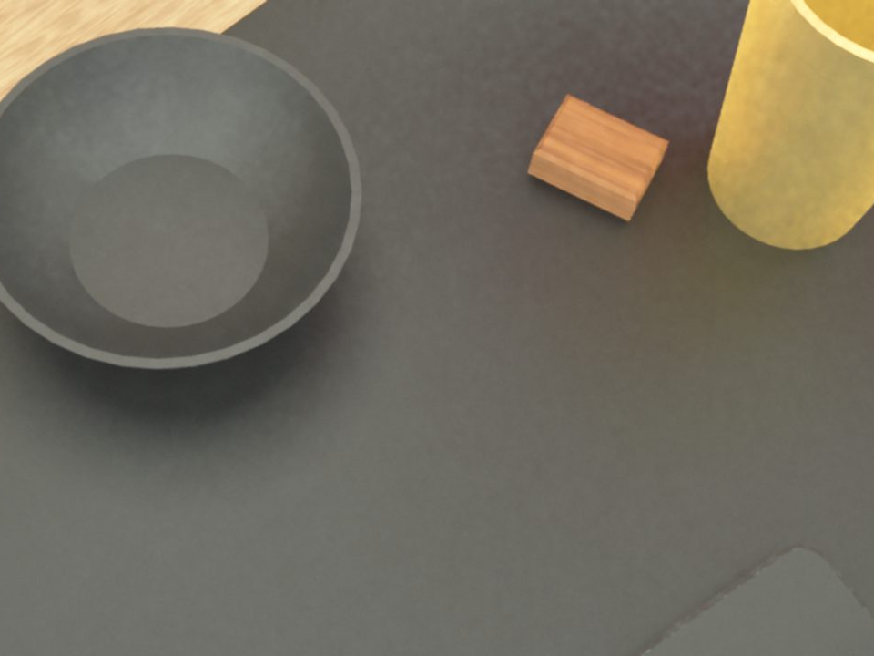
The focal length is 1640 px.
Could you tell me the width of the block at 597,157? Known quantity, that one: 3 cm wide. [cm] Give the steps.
Real size = 3.0 cm (from the question)
So the width is 3.0 cm.
